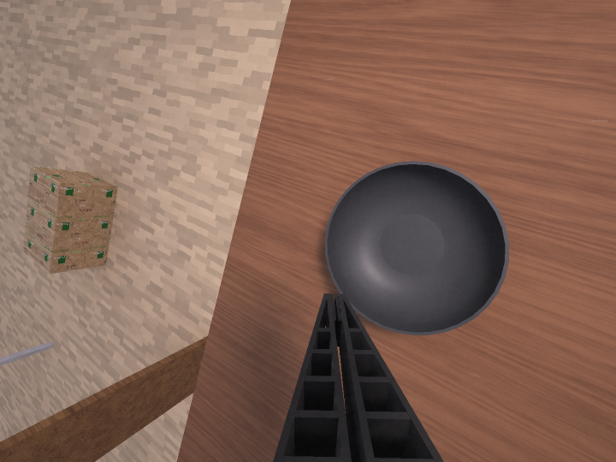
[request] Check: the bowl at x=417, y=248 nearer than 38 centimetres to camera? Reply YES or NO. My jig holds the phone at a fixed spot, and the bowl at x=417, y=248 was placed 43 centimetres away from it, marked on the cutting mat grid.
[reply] NO
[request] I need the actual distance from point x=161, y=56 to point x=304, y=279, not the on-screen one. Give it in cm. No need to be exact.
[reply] 239 centimetres
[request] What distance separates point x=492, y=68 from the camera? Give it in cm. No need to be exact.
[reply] It's 38 centimetres away.
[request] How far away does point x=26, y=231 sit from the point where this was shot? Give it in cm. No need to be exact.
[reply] 241 centimetres.
